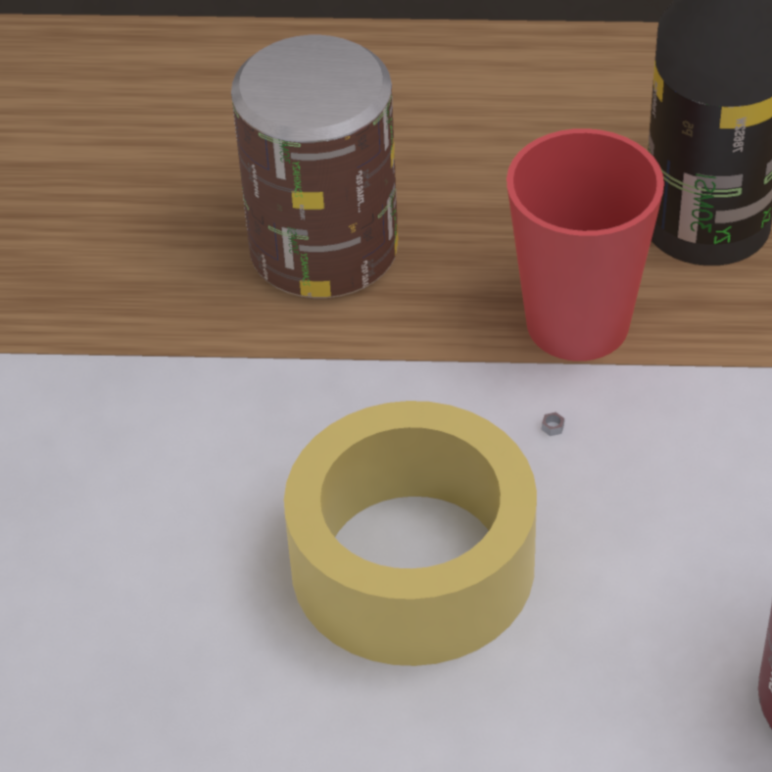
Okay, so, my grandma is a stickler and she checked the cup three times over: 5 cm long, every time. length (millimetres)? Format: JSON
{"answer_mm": 50}
